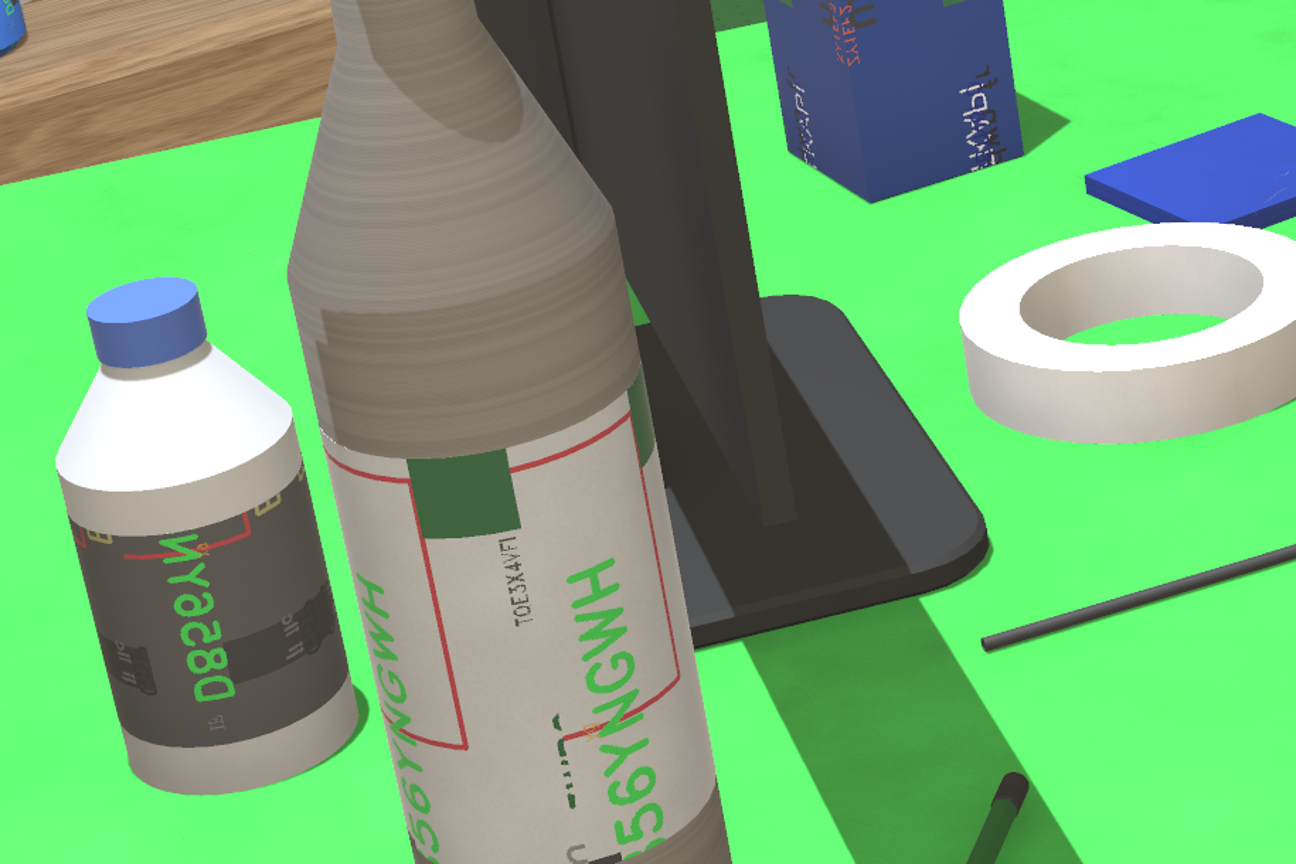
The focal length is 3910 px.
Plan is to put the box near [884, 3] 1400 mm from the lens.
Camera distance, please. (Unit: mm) ~1362 mm.
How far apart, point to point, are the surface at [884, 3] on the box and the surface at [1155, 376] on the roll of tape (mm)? ~248 mm.
